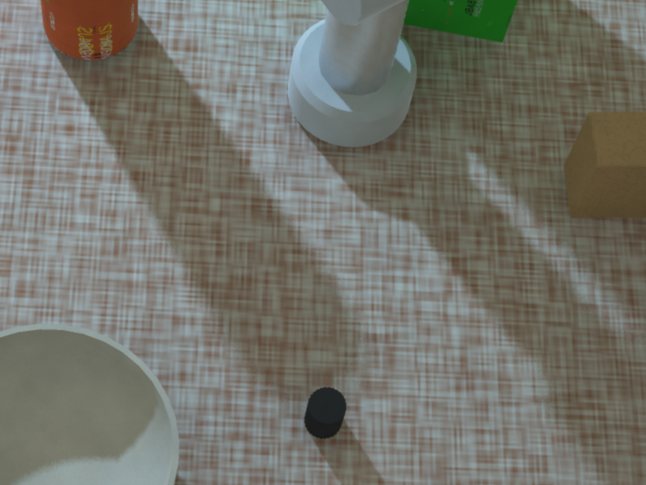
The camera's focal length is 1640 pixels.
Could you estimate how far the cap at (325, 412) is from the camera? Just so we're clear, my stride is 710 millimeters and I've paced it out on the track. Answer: 815 millimeters
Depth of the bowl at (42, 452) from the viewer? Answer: 812 millimeters
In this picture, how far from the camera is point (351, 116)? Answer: 879 millimeters
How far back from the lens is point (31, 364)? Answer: 817 millimeters
